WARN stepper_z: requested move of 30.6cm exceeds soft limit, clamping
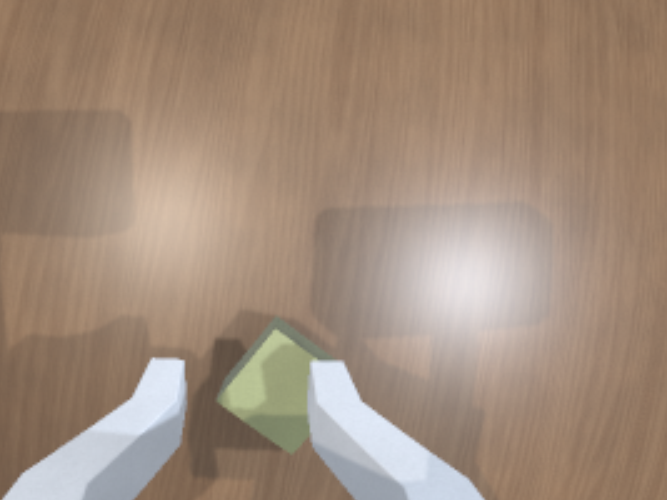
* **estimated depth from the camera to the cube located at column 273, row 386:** 15.4cm.
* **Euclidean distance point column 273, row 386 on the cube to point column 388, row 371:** 4.7cm.
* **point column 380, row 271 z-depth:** 18.4cm.
